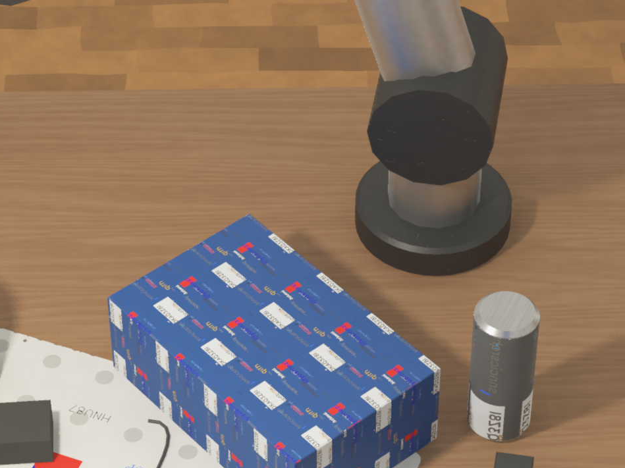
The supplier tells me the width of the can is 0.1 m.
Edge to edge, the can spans 0.1 m.
